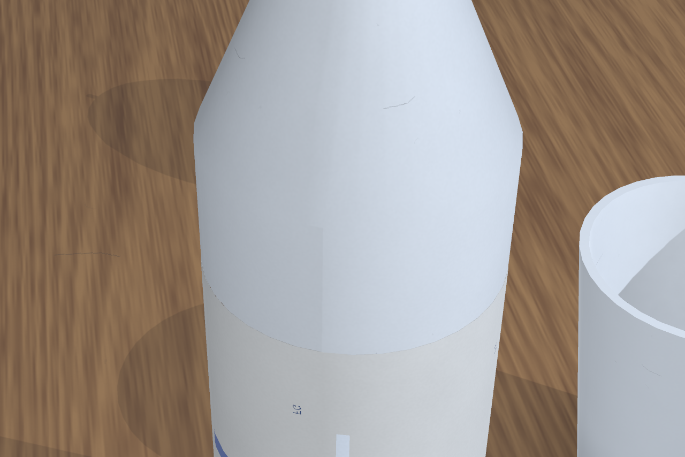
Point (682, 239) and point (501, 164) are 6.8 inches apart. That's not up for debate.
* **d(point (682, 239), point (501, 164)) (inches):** 6.8
